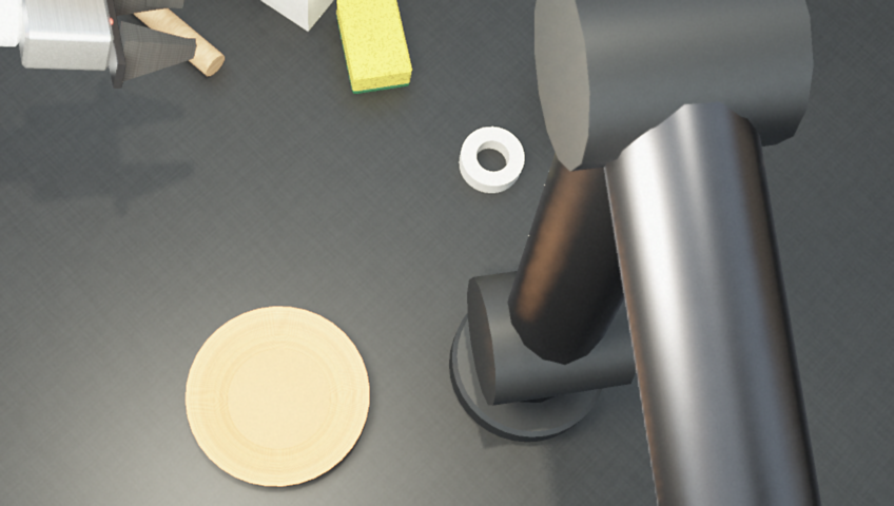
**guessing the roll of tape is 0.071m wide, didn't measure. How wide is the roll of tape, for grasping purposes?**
0.057m

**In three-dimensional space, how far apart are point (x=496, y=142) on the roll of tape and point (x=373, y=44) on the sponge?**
0.147m

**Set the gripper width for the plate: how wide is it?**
0.155m

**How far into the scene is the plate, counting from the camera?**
1.088m

